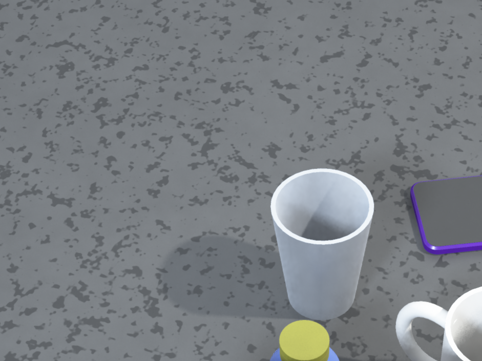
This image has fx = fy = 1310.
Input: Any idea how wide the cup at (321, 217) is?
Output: In reality, the cup at (321, 217) is 2.4 inches wide.
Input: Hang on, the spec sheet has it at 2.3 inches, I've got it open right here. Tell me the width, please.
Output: Width-wise, the cup at (321, 217) comes in at 2.3 inches.
